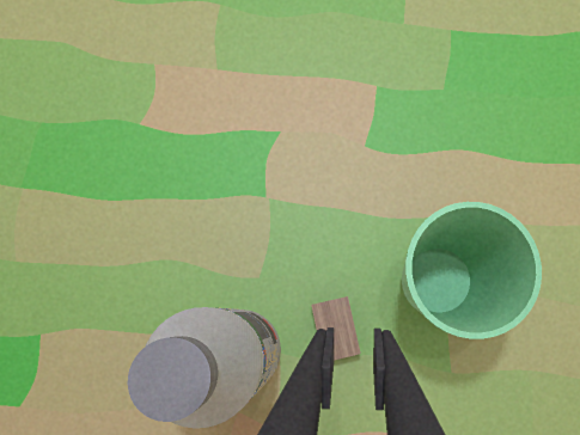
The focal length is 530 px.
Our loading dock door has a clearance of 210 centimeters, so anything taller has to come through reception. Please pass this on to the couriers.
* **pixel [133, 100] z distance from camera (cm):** 39
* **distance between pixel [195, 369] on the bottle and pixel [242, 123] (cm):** 22
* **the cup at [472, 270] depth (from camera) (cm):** 34
